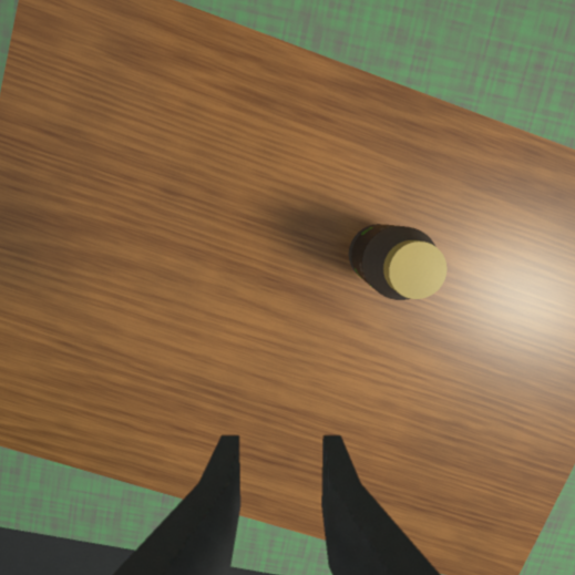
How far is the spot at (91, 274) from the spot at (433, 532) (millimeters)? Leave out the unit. 352
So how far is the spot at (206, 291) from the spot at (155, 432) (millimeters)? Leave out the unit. 124
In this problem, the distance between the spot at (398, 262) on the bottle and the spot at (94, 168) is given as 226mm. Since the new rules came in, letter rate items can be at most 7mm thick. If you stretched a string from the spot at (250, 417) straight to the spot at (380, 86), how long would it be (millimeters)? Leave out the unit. 265
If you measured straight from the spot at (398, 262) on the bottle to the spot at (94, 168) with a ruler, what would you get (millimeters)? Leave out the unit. 226
